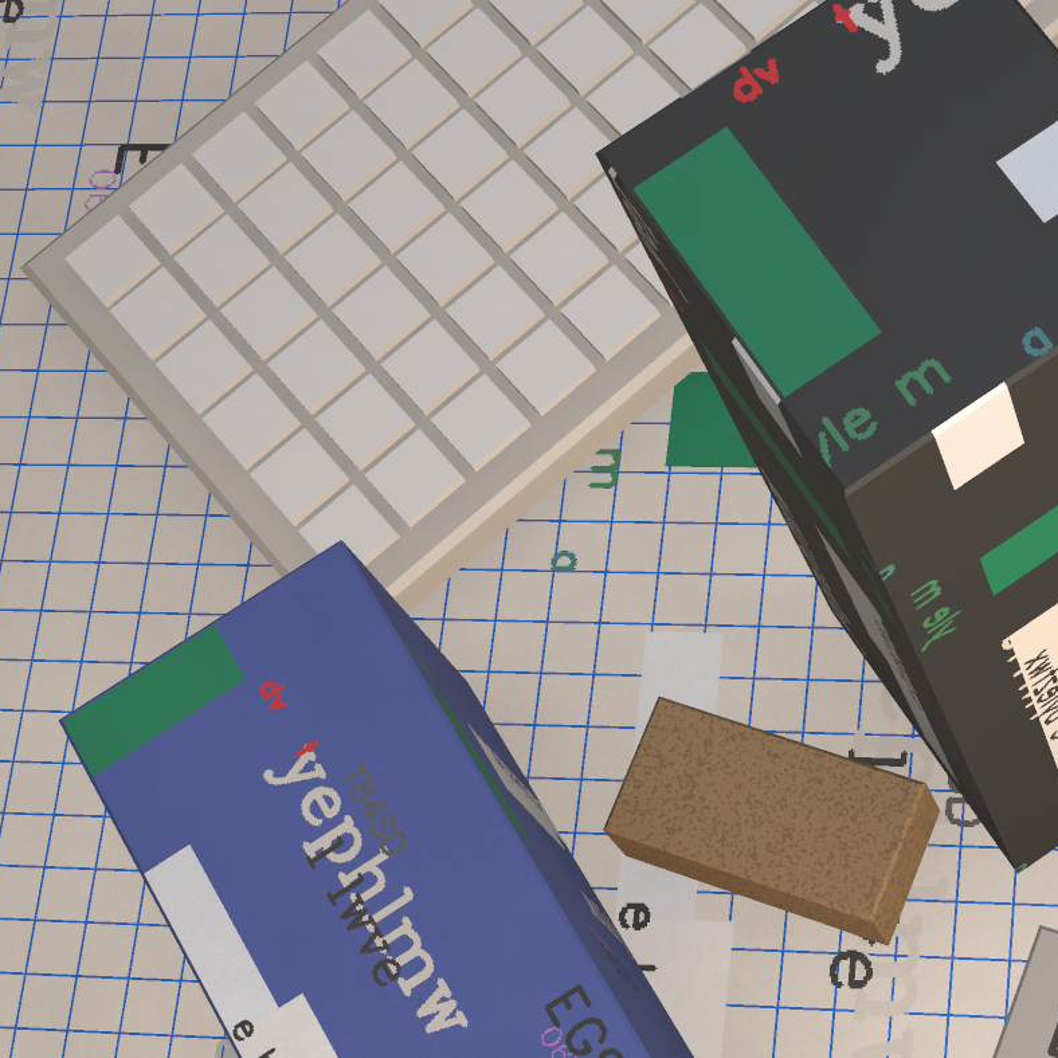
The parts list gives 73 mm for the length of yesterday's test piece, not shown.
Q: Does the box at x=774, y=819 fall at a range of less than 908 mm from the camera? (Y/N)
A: Y.
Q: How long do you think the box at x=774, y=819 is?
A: About 64 mm.
